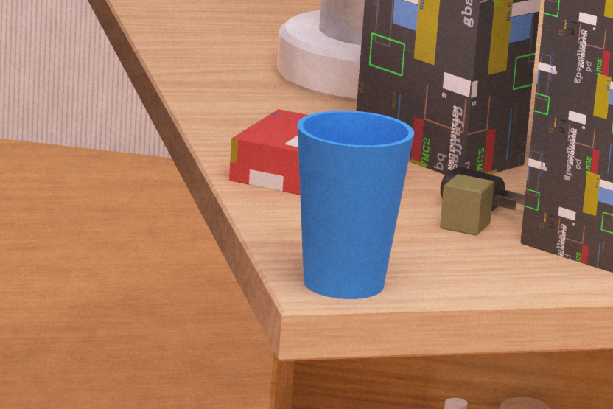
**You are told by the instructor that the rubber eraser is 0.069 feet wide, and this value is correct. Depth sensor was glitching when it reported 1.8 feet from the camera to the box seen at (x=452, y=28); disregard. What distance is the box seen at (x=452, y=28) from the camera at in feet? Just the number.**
5.1

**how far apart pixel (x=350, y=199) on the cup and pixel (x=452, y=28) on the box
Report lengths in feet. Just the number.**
0.8

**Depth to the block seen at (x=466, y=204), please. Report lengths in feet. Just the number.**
4.8

